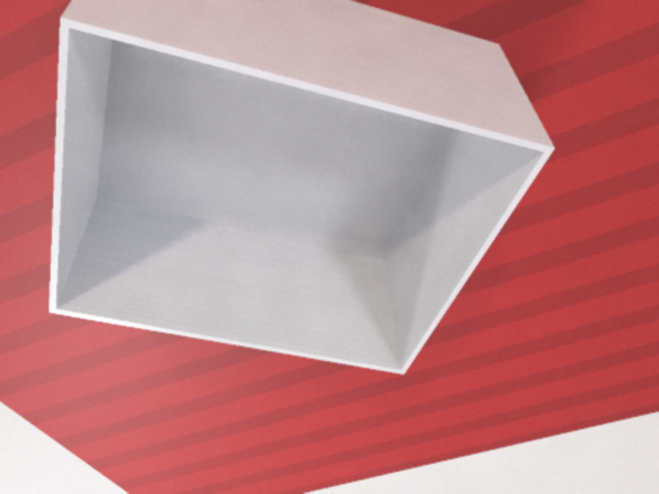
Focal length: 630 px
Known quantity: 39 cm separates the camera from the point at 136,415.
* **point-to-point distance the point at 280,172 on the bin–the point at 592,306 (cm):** 18.3
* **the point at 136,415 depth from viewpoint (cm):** 39
